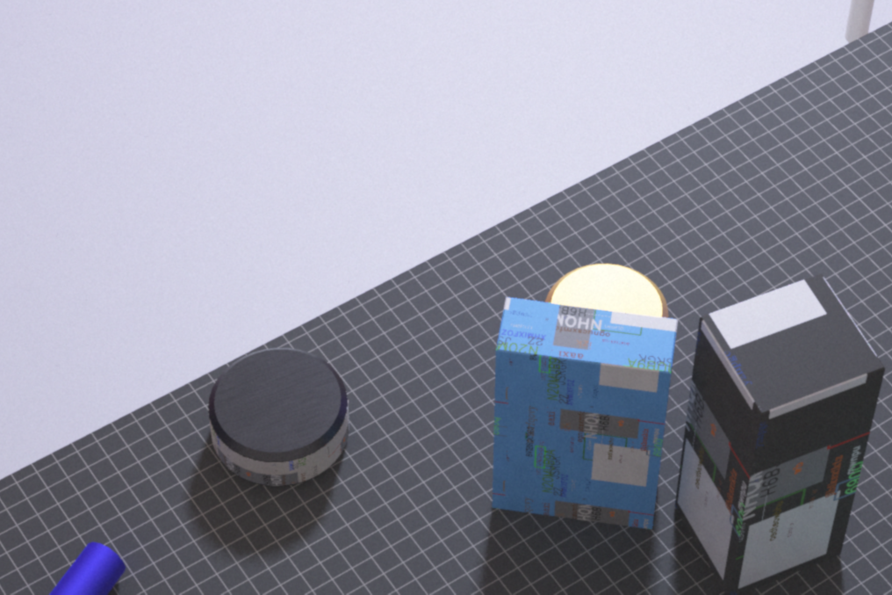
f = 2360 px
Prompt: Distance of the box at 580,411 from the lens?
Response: 135 centimeters

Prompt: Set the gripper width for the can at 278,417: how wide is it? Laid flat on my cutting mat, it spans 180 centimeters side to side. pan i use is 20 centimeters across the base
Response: I think there's been a mix-up: it looks like 8 centimeters, not 180 centimeters.

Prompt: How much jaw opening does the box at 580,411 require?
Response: 10 centimeters

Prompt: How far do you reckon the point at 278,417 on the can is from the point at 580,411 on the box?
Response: 20 centimeters

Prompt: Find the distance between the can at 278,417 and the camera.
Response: 143 centimeters

